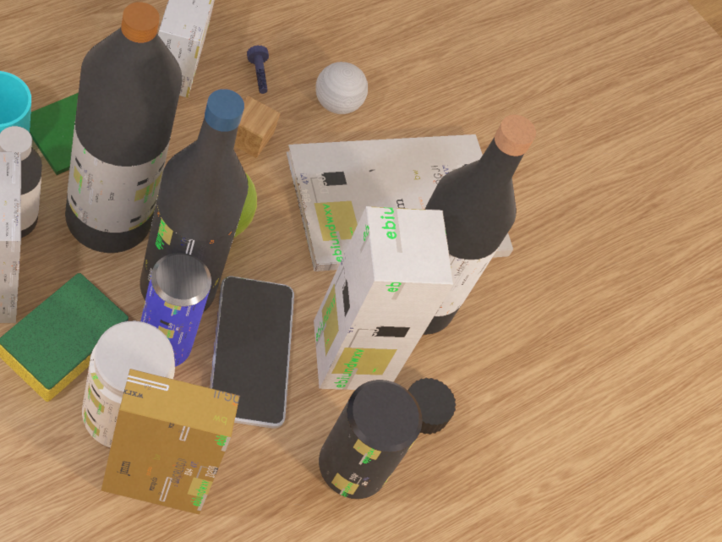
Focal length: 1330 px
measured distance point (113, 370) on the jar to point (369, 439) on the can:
22.2 cm
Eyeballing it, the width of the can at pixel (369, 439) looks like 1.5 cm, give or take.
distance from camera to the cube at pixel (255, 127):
138.3 cm
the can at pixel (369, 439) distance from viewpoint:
111.8 cm
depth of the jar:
111.2 cm
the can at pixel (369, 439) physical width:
6.3 cm
